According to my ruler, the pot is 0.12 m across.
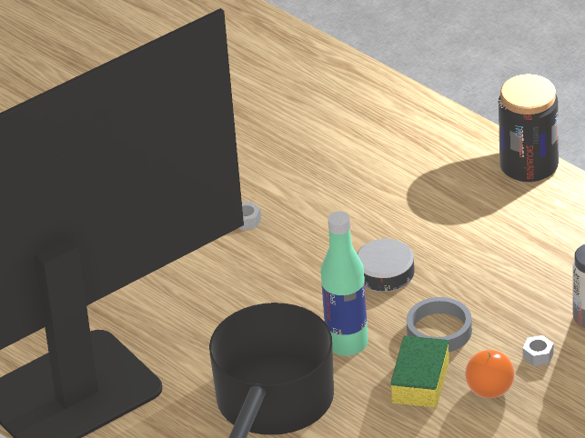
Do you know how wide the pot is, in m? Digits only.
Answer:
0.12
